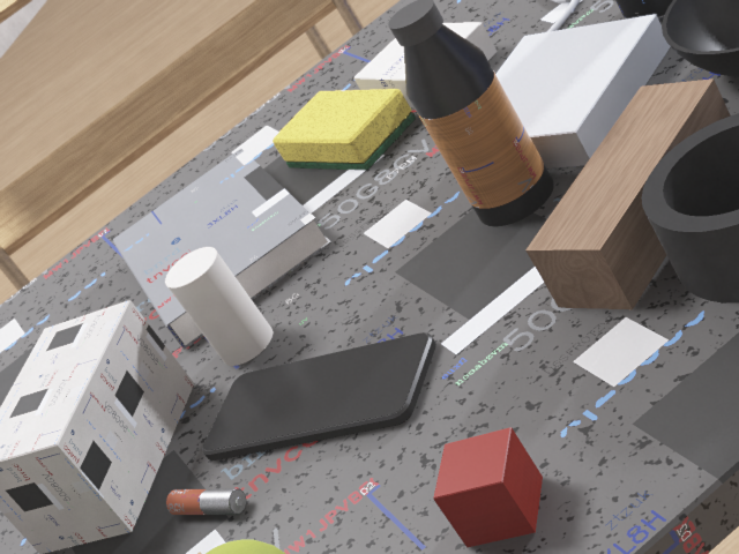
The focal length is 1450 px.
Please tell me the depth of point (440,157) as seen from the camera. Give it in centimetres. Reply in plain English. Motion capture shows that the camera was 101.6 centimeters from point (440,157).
You said it's 101.6 centimeters.
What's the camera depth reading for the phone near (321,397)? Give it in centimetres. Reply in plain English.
That's 84.2 centimeters.
